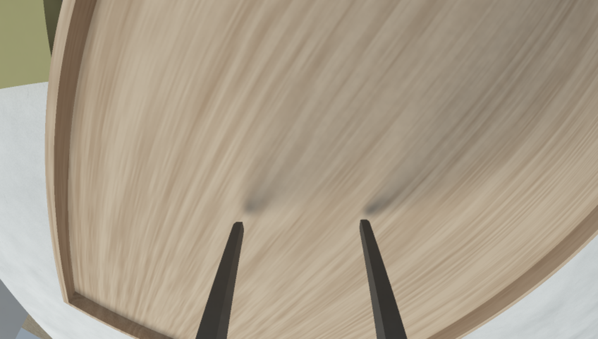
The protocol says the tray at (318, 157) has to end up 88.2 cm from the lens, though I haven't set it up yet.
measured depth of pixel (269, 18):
6.9 cm.
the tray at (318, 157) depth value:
9.1 cm.
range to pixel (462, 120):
8.1 cm.
